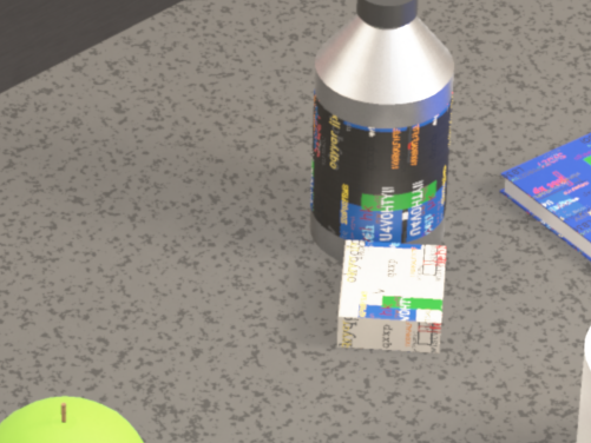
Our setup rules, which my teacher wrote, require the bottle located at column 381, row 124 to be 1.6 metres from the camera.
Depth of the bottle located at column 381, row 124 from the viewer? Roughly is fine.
1.9 metres
